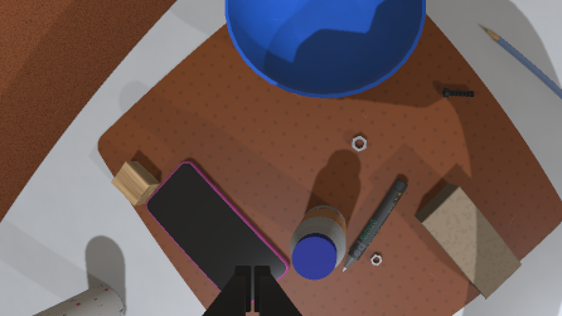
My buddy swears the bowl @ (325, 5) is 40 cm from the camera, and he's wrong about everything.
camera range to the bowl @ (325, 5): 35.8 cm.
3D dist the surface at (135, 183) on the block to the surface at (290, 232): 16 cm.
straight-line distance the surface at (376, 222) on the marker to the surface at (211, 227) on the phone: 15.8 cm.
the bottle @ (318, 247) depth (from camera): 25.3 cm.
